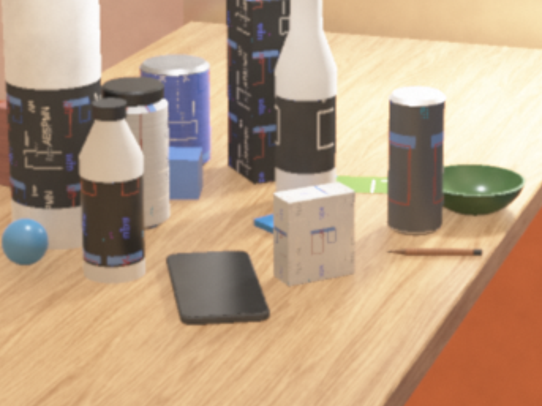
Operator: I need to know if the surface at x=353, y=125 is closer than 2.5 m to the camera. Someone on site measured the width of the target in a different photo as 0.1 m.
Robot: yes
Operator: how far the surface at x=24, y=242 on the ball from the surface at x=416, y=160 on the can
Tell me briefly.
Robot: Close to 0.4 m.
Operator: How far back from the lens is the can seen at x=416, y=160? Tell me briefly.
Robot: I'd estimate 1.7 m.
